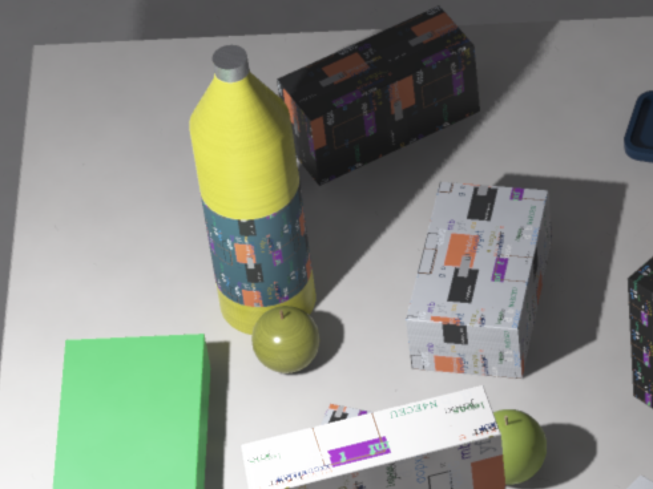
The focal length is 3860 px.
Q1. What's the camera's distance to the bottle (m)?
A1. Depth: 3.35 m.

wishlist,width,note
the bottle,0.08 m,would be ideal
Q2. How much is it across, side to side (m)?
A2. Maybe 0.09 m.

